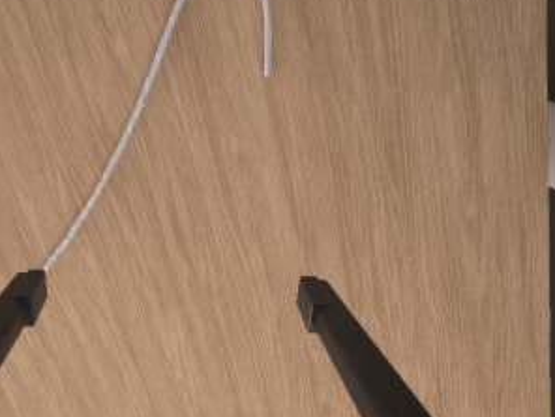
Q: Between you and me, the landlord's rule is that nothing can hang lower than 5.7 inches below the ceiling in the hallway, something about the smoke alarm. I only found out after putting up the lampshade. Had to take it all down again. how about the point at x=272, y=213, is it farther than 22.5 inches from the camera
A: nope
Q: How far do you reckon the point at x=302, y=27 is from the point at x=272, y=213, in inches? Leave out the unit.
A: 5.6
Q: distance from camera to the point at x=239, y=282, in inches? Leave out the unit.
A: 15.7
